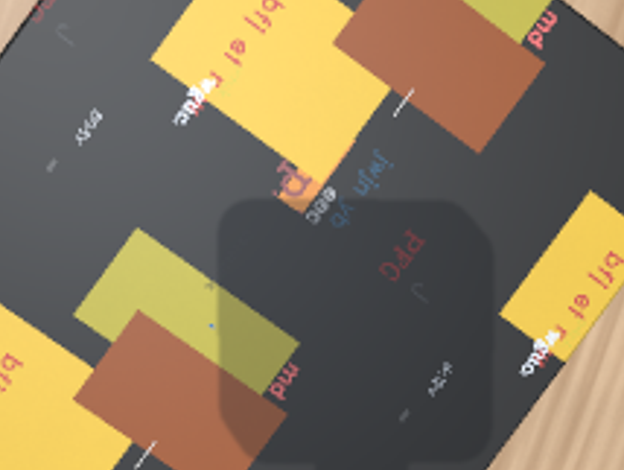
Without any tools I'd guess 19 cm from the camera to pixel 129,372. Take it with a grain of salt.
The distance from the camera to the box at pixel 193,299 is 16 cm.
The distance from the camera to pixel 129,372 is 16 cm.
